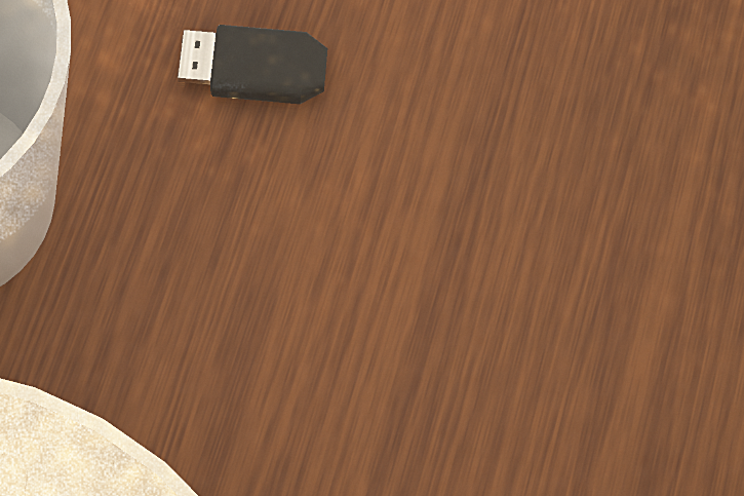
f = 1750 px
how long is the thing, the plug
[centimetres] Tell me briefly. 3.9 cm, roughly.
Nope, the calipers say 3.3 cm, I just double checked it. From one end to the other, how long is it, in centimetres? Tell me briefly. It's 3.3 cm long.
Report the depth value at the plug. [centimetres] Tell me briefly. 39.4 cm from the camera.
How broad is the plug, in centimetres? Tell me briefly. 1.6 cm wide.
